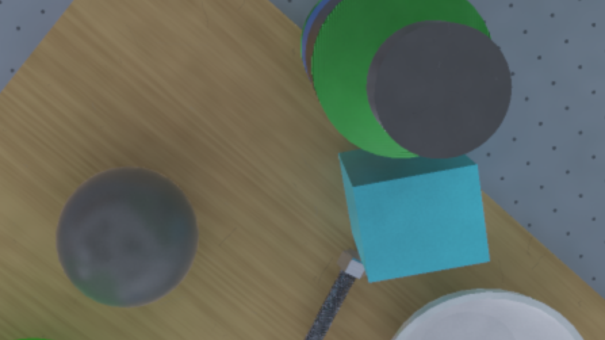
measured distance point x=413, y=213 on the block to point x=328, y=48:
89 millimeters
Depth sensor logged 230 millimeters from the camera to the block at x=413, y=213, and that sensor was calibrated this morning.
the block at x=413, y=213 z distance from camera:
230 millimeters
